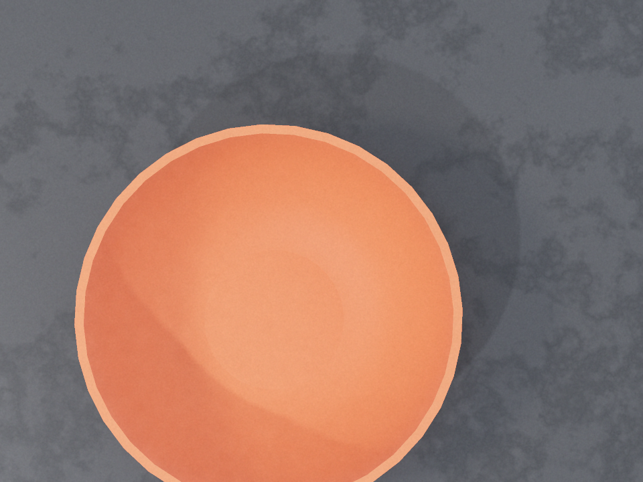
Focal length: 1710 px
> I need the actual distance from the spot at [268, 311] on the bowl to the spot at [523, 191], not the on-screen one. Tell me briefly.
approx 101 mm
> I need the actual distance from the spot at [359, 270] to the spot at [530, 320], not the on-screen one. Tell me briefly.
My estimate is 64 mm.
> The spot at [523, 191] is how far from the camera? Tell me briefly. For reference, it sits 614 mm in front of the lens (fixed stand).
614 mm from the camera.
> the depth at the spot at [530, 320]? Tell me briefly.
The camera is 611 mm from the spot at [530, 320].
